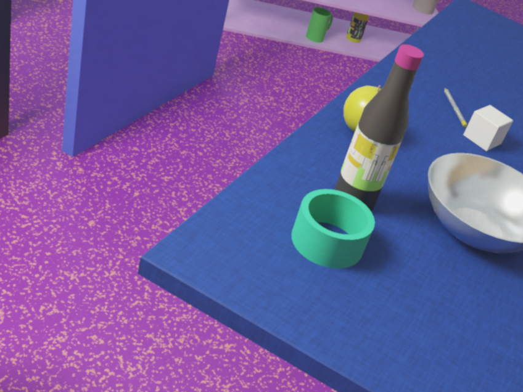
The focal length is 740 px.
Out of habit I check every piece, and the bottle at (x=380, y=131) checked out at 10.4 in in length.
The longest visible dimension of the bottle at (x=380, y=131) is 10.4 in.
